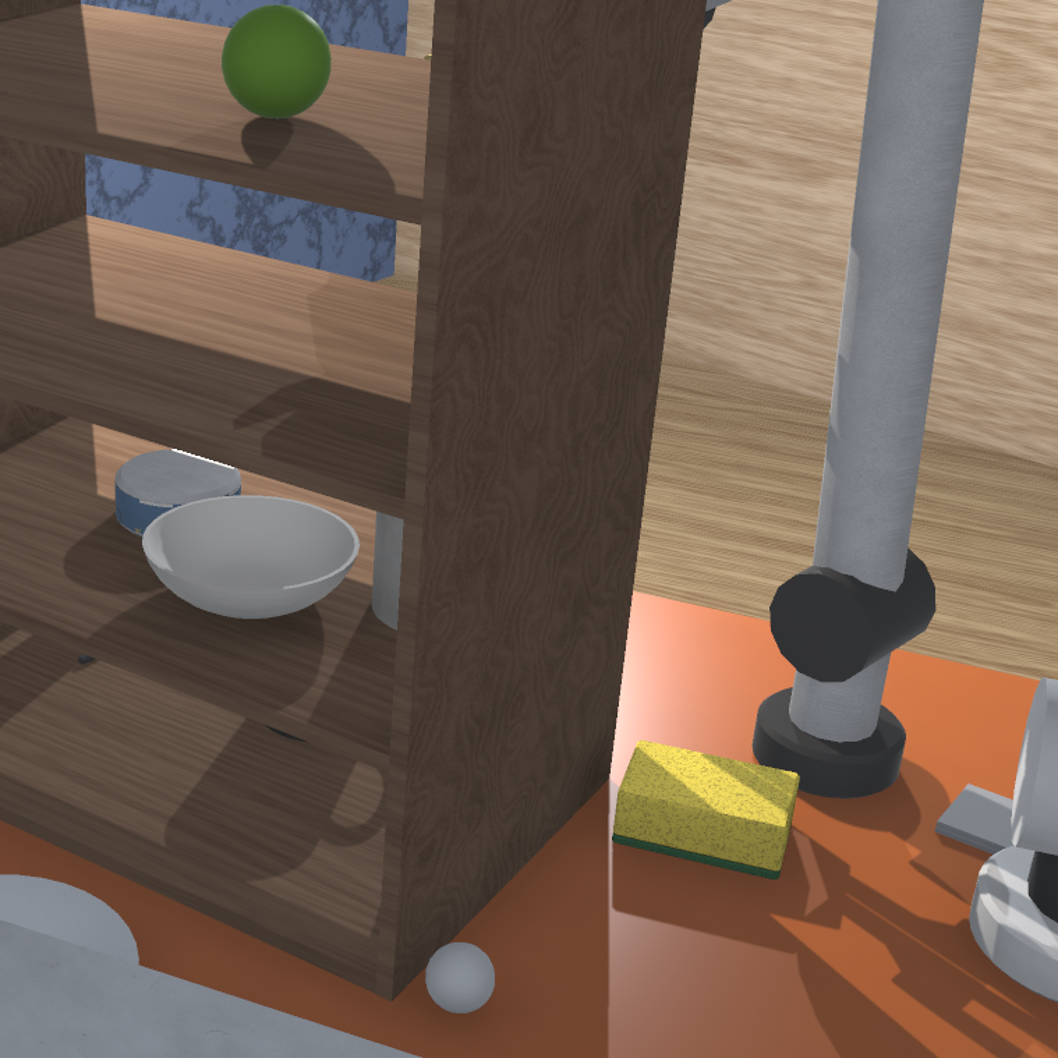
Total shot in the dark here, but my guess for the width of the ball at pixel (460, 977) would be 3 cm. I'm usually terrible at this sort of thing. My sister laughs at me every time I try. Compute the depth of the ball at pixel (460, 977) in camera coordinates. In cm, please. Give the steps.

Actual span ≈ 3.8 cm
Edge pixels: (425, 977), (494, 977)
Apparent span = 494 - 425 = 69 px
Focal length ≈ 1810 px
Distance from the camera = focal length × actual span / apparent span = 1810 × 3.8 / 69 = 99.7 cm
